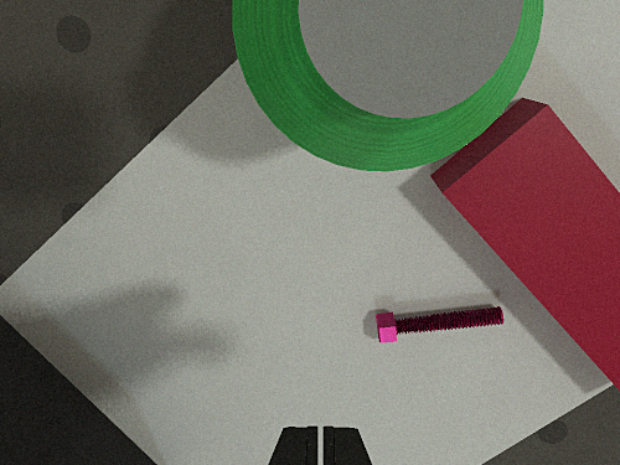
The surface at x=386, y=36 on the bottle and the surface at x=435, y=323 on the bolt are 17.6 cm apart.
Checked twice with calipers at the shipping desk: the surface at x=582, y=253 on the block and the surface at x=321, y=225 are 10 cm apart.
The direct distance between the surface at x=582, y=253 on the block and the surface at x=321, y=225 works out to 10 cm.
